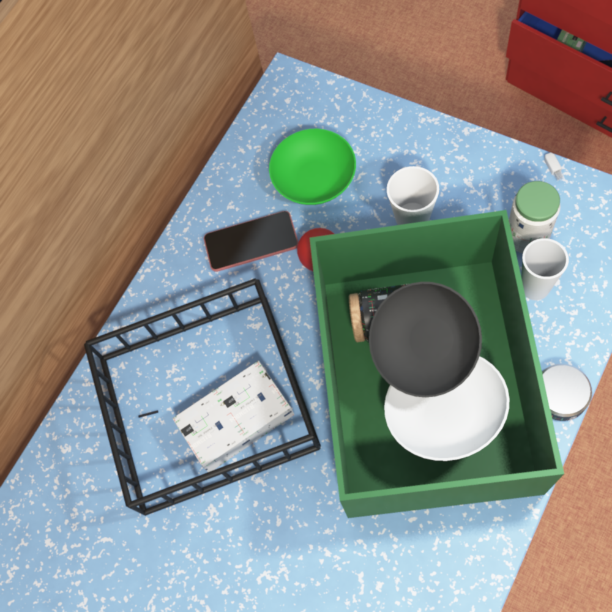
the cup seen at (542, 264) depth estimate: 1354 mm
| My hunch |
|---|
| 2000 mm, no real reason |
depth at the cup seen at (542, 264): 1354 mm
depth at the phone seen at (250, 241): 1465 mm
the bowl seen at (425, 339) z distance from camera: 1241 mm
